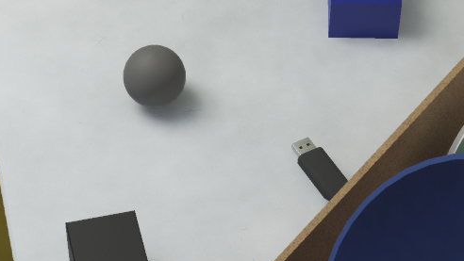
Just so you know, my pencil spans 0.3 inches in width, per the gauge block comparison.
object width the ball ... 1.5 inches.
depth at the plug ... 40.2 inches.
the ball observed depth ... 40.8 inches.
